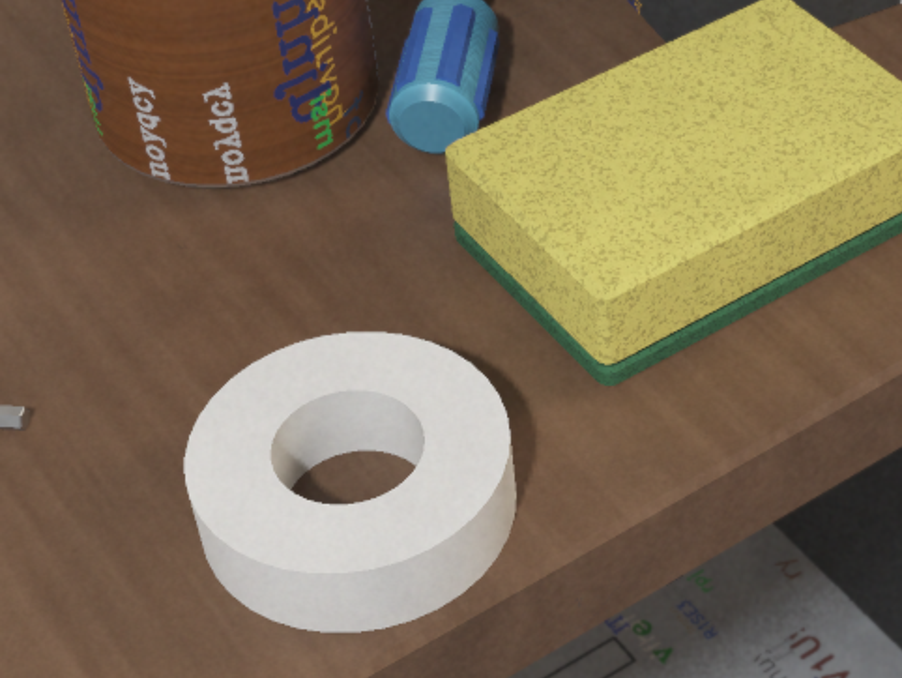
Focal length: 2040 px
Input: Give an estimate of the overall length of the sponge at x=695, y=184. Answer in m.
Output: 0.105 m
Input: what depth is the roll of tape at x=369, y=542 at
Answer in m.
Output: 0.404 m
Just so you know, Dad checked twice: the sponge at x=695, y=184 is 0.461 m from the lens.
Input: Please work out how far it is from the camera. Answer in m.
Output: 0.461 m
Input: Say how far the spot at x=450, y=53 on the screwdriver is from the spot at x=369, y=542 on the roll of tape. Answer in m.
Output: 0.153 m
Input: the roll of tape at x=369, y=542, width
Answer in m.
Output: 0.065 m
